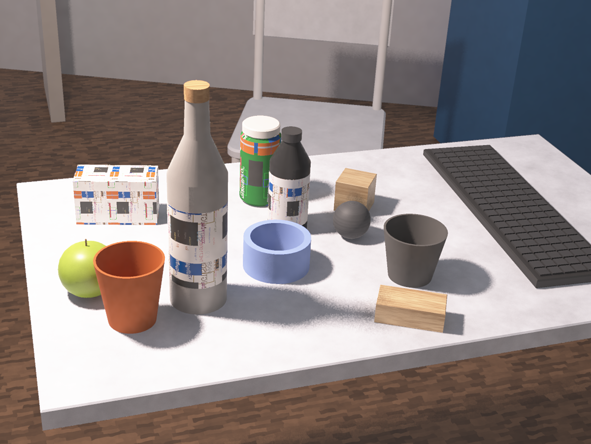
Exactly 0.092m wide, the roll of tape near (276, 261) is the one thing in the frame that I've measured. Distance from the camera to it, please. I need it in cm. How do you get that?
Actual size ≈ 9.2 cm, as given
Endpoints: (242, 250), (309, 253)
Size in pixels = √((309 - 242)² + (253 - 250)²) = 67 px
Focal length ≈ 910 px
Depth = focal length · actual size / size in pixels = 910 · 9.2 / 67 = 125.0 cm
